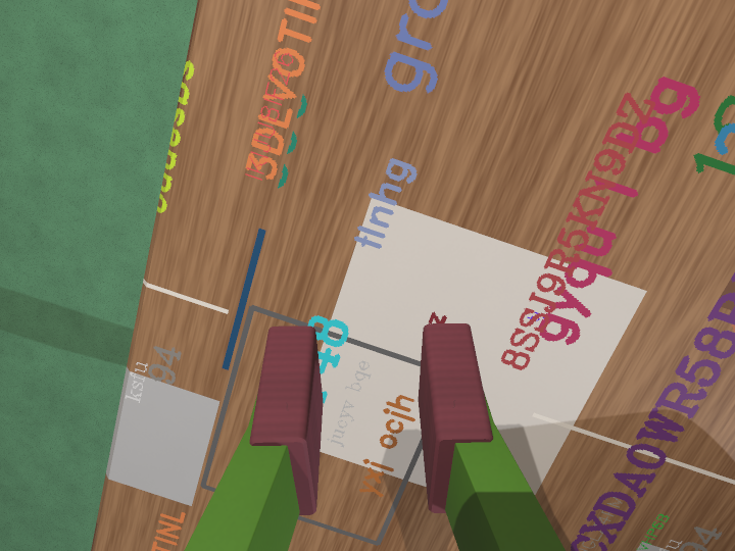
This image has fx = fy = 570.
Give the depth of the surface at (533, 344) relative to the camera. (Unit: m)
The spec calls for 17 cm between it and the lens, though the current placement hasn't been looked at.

About 0.166 m

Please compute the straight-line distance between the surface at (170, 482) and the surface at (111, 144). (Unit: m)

About 0.953 m

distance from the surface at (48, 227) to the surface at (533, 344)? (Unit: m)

About 1.126 m

